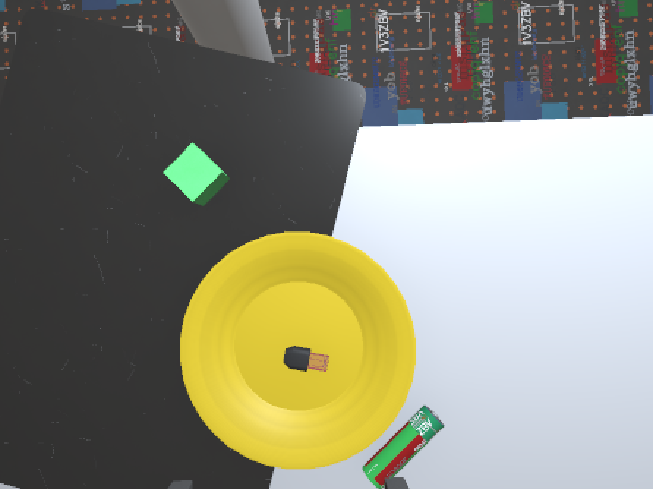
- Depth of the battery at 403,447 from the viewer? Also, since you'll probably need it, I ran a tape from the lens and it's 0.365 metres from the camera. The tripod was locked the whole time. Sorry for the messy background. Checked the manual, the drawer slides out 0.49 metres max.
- 0.365 metres
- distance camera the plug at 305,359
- about 0.368 metres
